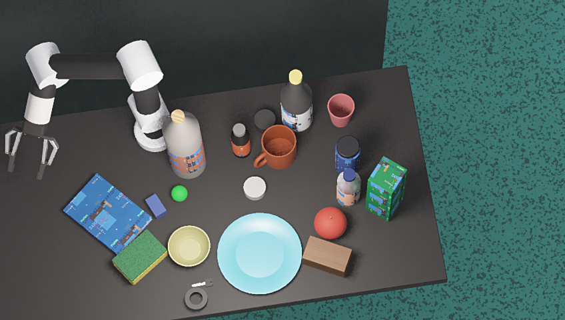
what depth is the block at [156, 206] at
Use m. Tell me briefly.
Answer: 3.78 metres.
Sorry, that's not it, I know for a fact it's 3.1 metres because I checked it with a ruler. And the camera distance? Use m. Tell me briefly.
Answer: I'll go with the given 3.1 metres.
